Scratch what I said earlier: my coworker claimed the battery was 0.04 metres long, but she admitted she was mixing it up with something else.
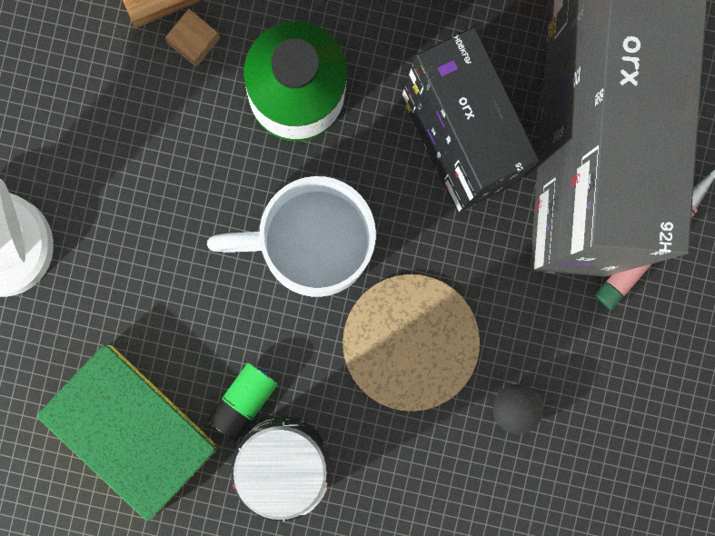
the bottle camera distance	1.169 metres
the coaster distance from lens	1.303 metres
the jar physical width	0.063 metres
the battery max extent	0.05 metres
